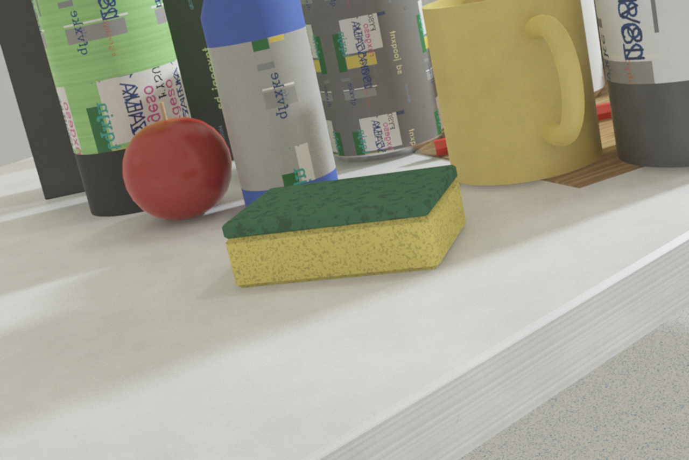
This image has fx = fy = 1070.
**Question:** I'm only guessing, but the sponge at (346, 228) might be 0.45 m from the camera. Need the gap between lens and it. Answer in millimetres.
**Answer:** It's roughly 433 mm from the lens.

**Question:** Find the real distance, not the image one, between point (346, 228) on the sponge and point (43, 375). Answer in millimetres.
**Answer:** Straight line: 131 mm.

